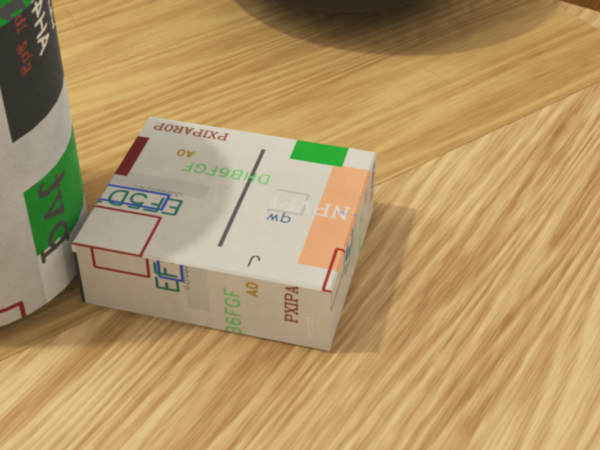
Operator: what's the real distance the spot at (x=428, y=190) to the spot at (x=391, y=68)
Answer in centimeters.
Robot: 8.6
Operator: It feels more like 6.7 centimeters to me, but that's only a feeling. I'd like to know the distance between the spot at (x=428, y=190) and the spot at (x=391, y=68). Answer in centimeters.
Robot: 8.6
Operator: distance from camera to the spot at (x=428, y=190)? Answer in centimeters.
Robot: 41.6
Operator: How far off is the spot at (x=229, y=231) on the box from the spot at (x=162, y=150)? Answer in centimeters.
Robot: 5.1
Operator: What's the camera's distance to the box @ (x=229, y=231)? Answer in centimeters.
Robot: 35.4
